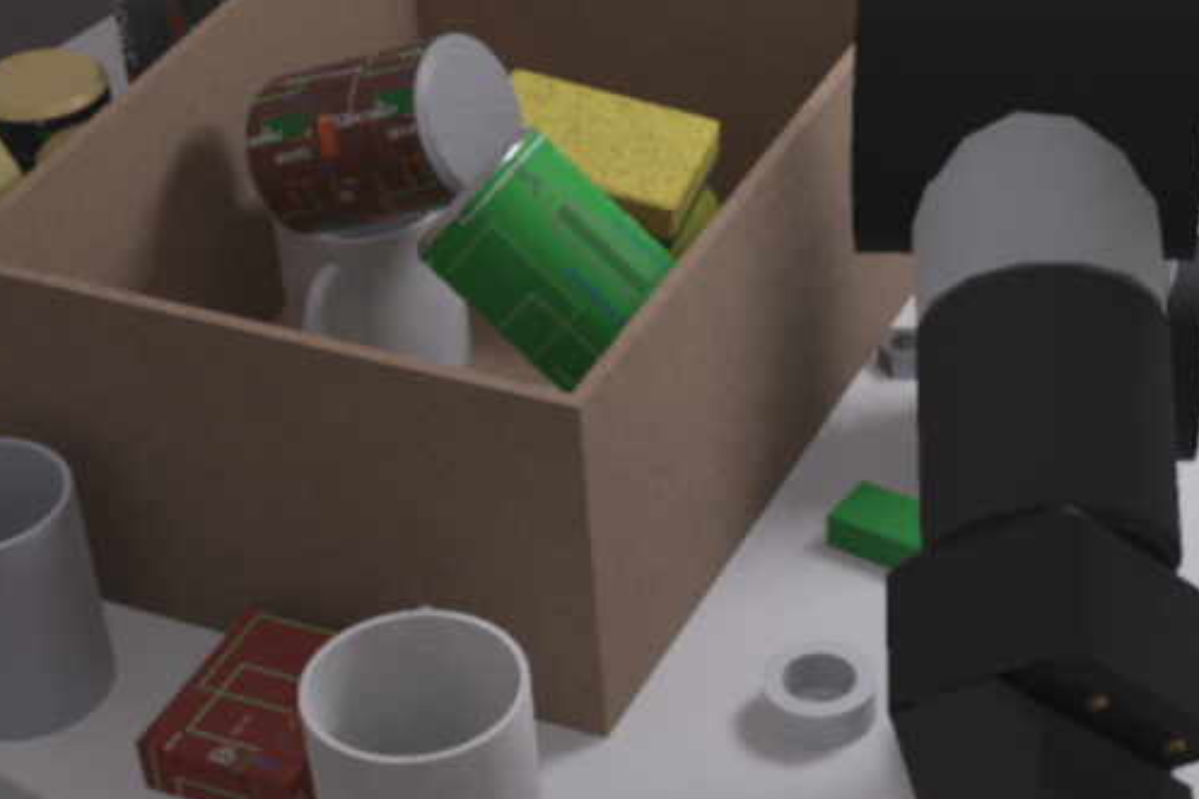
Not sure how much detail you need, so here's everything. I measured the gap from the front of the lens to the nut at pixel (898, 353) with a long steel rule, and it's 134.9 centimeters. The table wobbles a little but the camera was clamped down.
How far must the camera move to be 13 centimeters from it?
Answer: 121.9 centimeters
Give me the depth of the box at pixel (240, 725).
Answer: 115.2 centimeters
